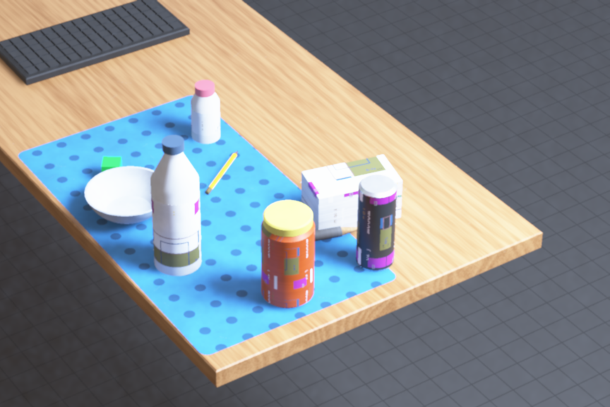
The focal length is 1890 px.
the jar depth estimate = 251 cm.
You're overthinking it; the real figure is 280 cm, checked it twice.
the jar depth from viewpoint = 280 cm.
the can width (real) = 6 cm.
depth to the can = 288 cm.
